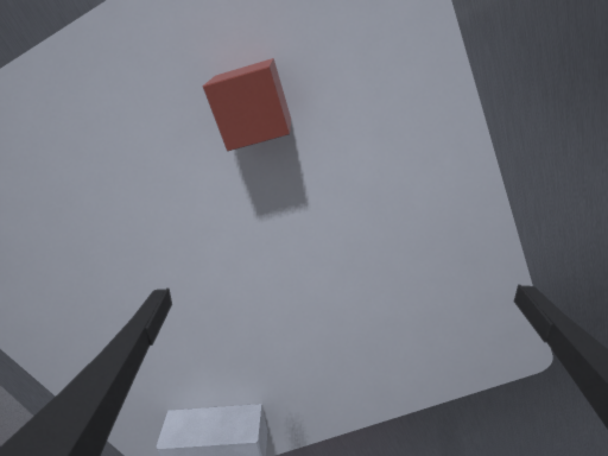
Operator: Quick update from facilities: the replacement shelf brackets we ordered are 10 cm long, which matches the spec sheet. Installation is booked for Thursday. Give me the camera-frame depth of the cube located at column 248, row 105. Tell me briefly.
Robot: Depth: 18.8 cm.
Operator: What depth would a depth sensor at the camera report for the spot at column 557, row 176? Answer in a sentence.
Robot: The spot at column 557, row 176 sits about 24 cm away.
